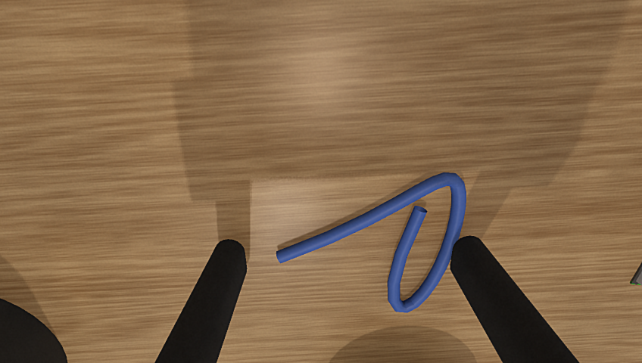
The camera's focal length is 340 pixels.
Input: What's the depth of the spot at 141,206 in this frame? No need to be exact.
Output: About 6 inches
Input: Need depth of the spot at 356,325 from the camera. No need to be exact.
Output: About 7 inches
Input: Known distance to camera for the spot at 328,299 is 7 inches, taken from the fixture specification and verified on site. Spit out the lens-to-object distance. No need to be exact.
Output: 7 inches
